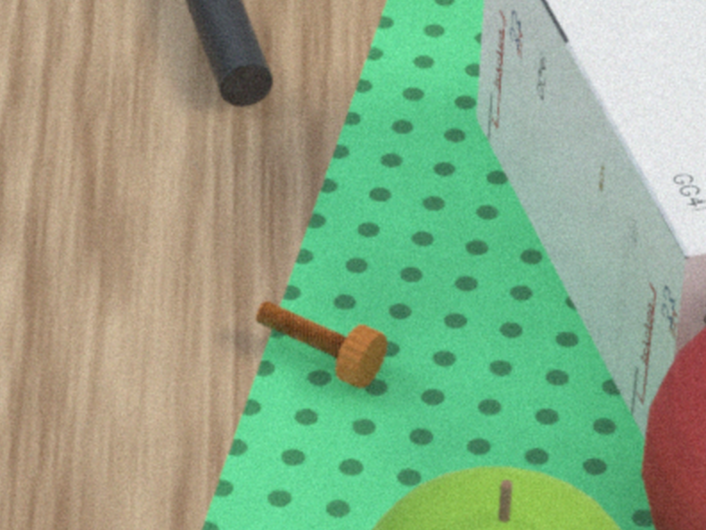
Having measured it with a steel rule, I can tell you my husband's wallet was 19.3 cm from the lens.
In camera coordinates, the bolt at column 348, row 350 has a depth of 84.9 cm.
